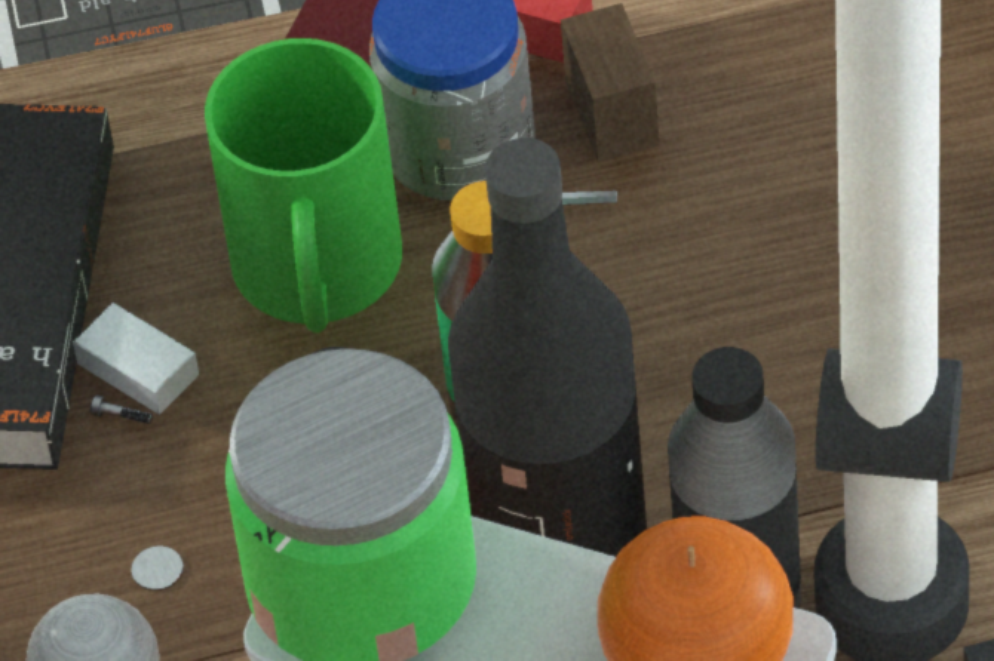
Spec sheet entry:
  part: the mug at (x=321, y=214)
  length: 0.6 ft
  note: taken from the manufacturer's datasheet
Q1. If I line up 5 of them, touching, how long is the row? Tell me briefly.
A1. That comes to 3 ft.

